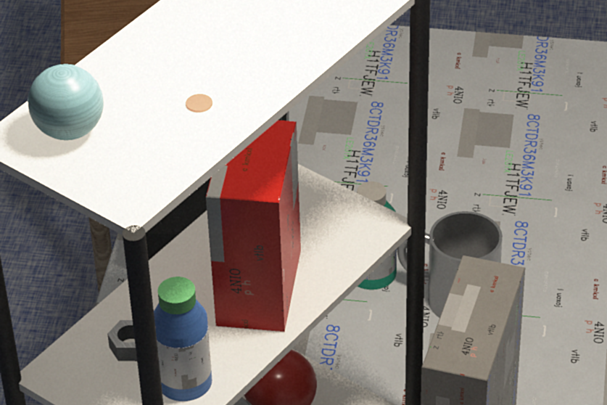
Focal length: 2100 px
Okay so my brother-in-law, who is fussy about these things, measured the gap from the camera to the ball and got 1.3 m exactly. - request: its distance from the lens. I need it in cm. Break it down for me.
Distance = 130.0 cm, as given
Answer: 130.0 cm
